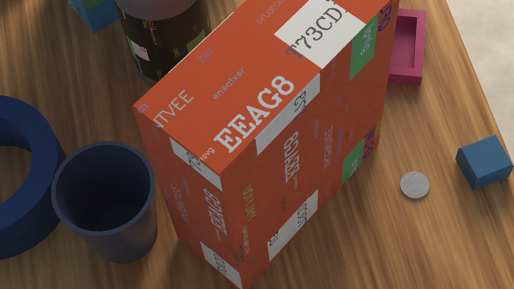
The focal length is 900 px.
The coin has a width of 0.9 in.
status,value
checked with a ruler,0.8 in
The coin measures 0.8 in across.
